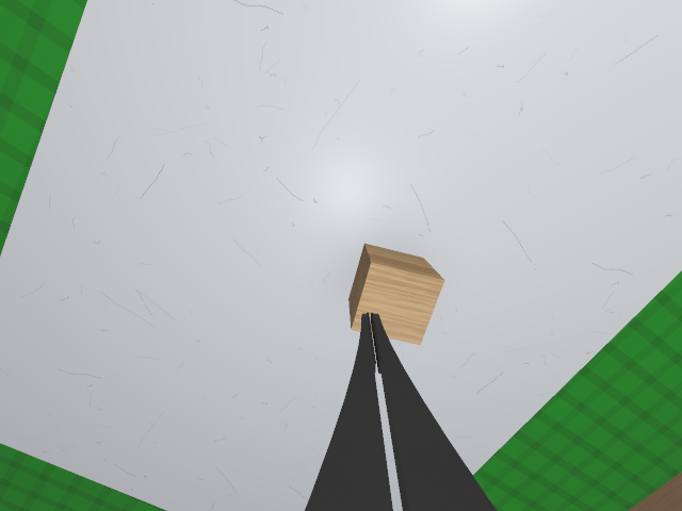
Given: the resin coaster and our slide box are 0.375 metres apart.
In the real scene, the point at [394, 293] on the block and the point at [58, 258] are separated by 0.24 metres, point to point.
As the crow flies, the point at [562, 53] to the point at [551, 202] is 0.091 metres.
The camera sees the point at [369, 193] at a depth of 0.204 metres.
